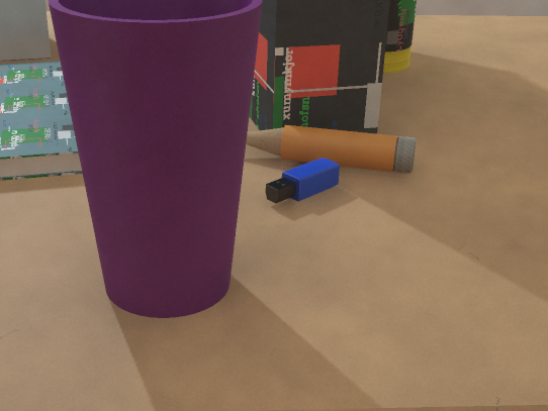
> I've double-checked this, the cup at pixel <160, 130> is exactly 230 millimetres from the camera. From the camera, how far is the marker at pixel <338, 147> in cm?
38.1 cm
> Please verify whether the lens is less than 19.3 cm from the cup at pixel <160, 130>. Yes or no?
no
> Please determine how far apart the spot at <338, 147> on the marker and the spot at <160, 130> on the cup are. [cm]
16.5 cm
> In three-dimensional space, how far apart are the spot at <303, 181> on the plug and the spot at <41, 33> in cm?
28.1 cm
